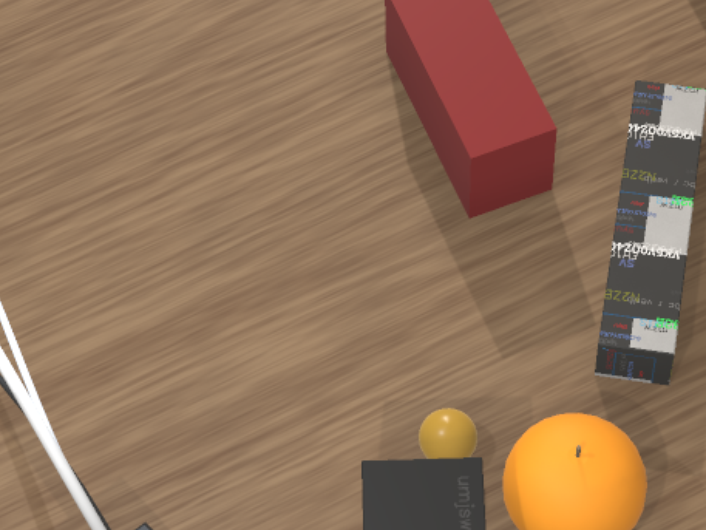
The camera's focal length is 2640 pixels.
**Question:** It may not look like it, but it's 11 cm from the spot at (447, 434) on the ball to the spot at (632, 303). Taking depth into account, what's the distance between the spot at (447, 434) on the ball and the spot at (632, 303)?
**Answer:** The answer is 11 cm.

